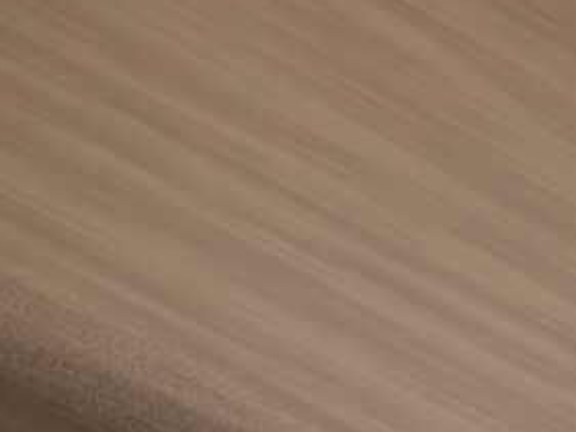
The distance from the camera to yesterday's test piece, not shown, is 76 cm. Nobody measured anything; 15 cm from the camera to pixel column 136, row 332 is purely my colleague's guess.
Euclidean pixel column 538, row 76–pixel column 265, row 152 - 4 cm
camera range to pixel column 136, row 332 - 13 cm
